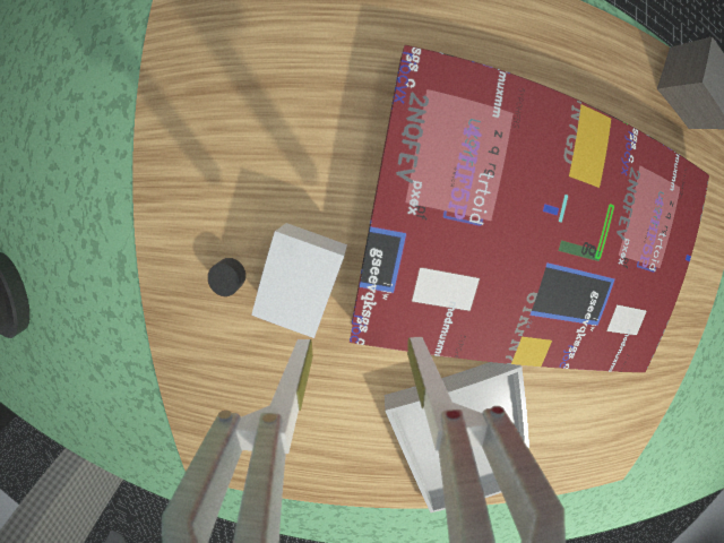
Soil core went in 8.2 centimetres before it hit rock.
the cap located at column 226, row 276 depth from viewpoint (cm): 19.5
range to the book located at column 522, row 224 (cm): 17.1
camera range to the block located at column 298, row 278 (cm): 18.1
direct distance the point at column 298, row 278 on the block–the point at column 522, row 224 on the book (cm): 12.5
